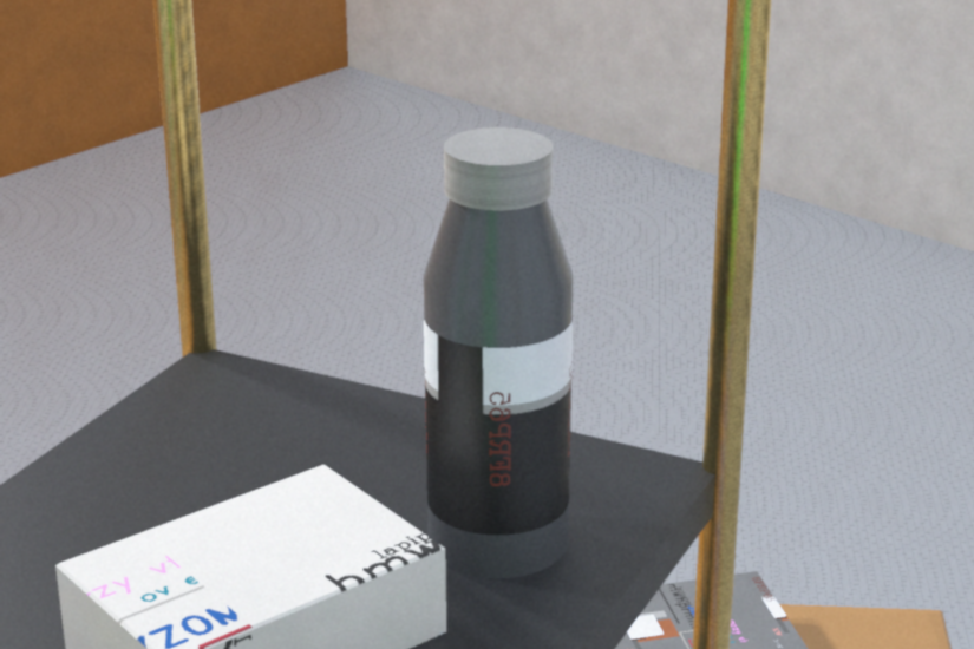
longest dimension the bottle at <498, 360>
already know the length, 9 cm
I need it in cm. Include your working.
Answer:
Real size = 9.0 cm (from the question)
Answer: 9.0 cm
